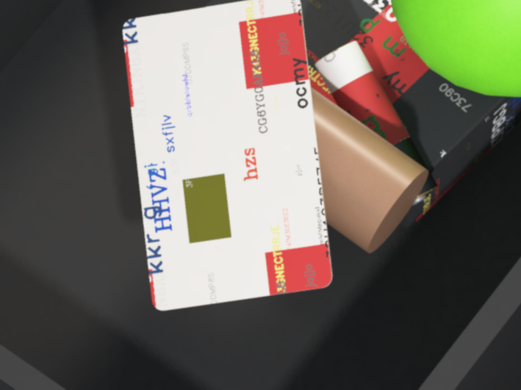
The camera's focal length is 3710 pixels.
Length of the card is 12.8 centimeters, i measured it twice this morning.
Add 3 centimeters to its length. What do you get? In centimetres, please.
It works out to 15.8 centimeters.
